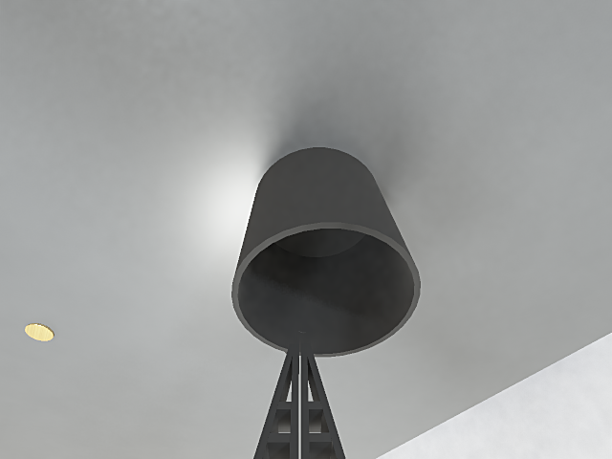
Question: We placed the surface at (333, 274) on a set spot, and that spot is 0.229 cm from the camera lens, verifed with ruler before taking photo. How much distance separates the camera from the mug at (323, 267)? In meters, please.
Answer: 0.238 m

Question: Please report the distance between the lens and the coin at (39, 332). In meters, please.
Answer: 0.296 m

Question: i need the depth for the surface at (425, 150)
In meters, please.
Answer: 0.205 m

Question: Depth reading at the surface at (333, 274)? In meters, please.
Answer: About 0.229 m, going by the photo. Is 0.229 cm a typo?

